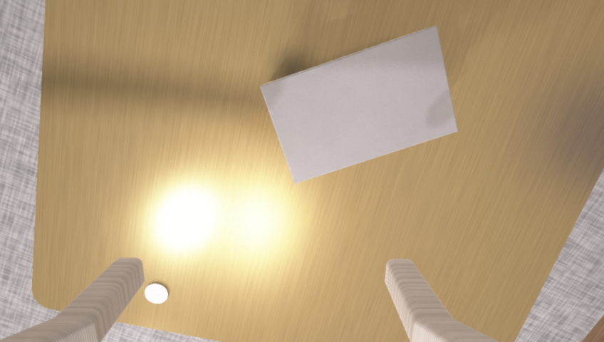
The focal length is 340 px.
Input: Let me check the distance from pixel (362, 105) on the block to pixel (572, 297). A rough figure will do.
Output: 0.27 m
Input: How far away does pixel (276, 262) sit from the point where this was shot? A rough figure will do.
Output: 0.27 m
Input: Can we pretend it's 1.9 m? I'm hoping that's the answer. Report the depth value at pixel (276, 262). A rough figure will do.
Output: 0.27 m
